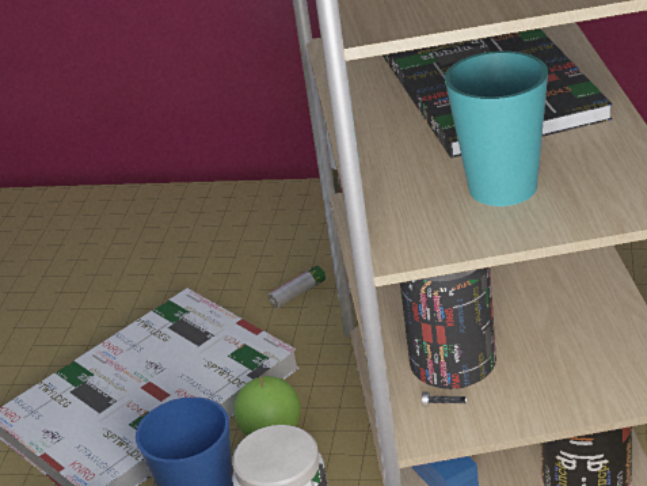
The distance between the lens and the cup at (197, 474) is 1040 mm.
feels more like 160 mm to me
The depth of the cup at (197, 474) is 1040 mm.
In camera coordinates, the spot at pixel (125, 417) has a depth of 1186 mm.
